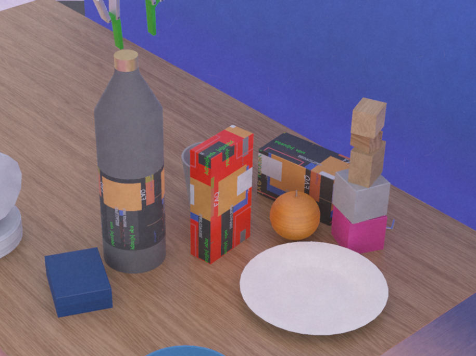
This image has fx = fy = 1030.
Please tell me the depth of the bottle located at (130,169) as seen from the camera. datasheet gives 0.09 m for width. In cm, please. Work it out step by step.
Real span ≈ 9.0 cm (your figure)
Edge pixels: (97, 163), (163, 159)
Span in the image = √((163 − 97)² + (163 − 159)²) = 66 px
Depth = focal length × real span / span in the image = 1030 × 9.0 / 66 = 140.5 cm
